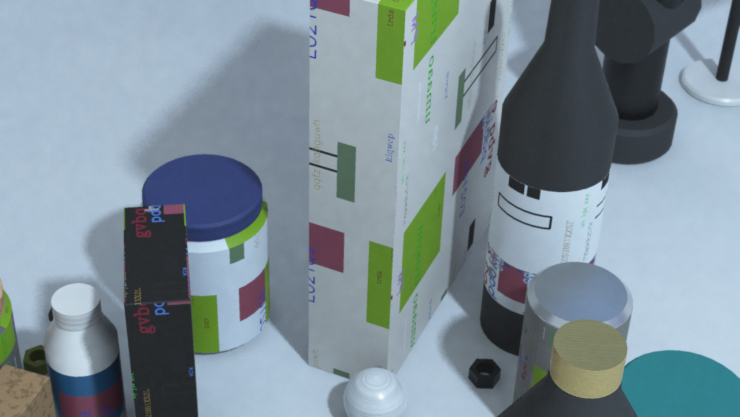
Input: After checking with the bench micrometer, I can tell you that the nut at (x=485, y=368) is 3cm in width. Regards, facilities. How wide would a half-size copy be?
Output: It works out to 1.5cm.
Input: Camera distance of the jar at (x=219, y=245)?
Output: The jar at (x=219, y=245) has a depth from the camera of 131.9cm.
